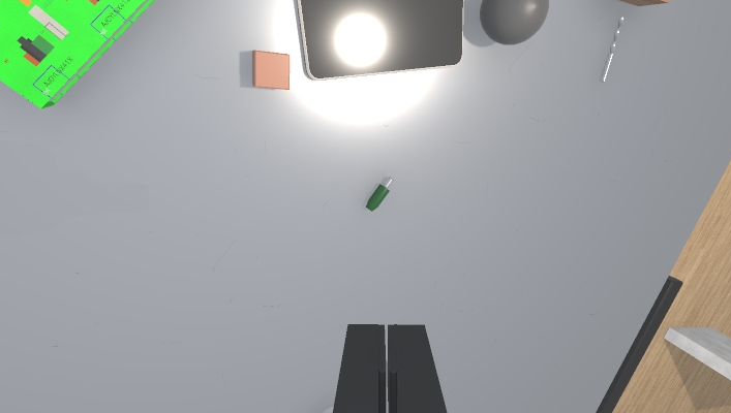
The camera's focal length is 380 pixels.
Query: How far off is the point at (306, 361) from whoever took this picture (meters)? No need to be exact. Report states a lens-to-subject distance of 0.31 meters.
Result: The stated value is 0.31 meters.
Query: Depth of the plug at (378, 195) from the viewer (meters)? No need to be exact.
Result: Depth: 0.27 meters.
